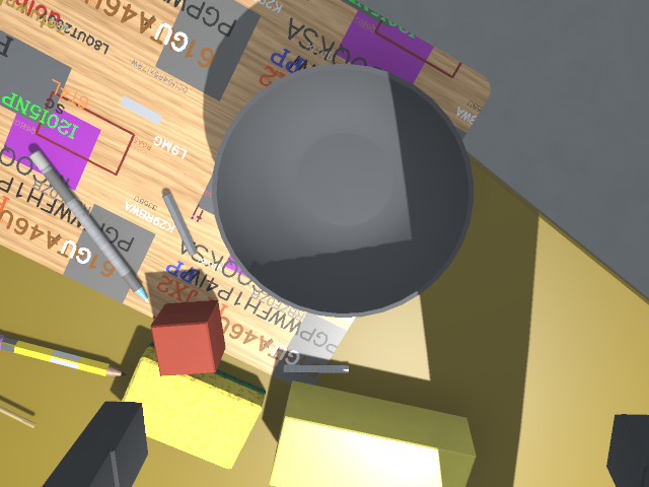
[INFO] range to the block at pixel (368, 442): 47.8 centimeters
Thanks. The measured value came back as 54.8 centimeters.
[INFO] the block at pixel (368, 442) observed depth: 54.8 centimeters
